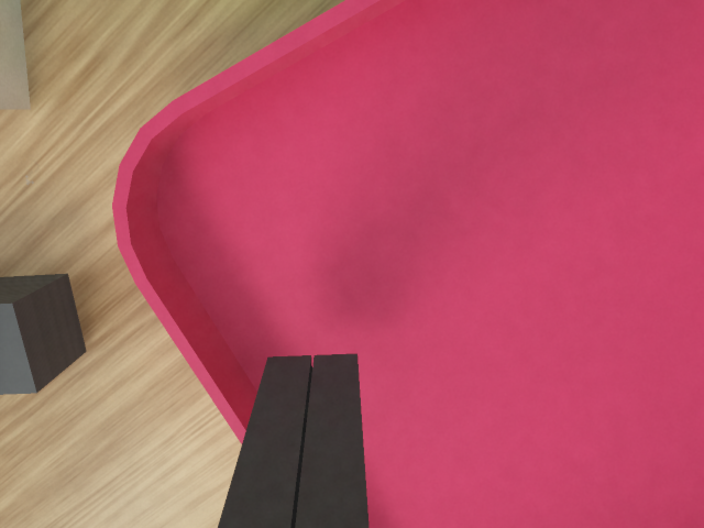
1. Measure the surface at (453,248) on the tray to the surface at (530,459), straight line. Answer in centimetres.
~7.7 cm.
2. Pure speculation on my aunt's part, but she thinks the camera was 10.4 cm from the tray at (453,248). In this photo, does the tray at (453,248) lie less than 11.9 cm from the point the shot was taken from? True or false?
False.
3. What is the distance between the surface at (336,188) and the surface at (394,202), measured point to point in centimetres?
~1.7 cm.
